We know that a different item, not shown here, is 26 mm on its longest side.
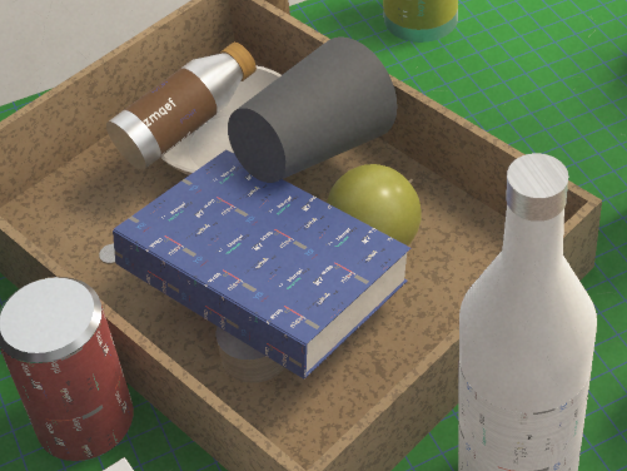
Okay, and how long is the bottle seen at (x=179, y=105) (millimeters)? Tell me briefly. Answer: Estimated 129 mm.
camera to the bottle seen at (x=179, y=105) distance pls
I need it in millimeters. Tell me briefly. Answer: 984 mm.
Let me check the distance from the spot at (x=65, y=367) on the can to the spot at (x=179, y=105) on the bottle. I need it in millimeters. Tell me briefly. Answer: About 263 mm.
